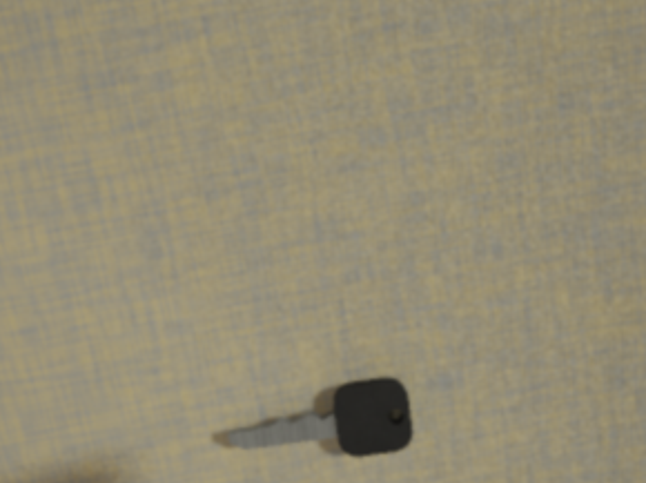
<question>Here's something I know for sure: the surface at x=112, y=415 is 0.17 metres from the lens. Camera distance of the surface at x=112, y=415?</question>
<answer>0.17 metres</answer>
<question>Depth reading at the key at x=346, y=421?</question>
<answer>0.169 metres</answer>
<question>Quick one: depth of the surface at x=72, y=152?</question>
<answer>0.158 metres</answer>
